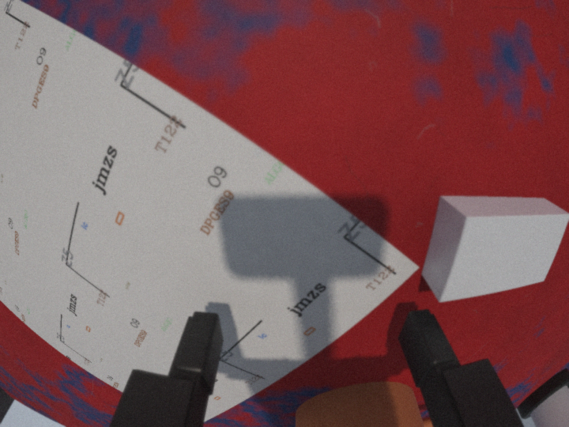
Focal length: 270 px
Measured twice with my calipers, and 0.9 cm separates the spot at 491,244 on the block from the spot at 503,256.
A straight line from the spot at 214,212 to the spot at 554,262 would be 16.1 cm long.
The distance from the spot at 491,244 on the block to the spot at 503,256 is 0.9 cm.
